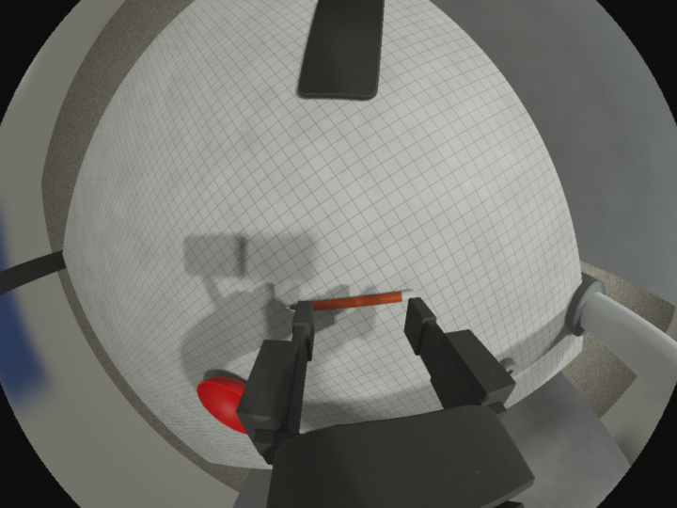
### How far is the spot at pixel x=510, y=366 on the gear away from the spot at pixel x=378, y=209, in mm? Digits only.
260

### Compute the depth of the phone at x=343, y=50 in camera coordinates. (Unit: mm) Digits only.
158

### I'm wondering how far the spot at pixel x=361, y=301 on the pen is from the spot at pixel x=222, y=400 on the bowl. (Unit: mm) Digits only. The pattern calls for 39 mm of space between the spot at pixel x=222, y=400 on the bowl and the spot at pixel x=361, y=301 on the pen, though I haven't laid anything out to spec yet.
303

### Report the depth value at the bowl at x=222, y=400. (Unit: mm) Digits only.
286

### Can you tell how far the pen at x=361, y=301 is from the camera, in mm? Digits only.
213

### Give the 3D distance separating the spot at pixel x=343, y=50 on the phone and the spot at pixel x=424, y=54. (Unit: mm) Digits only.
84

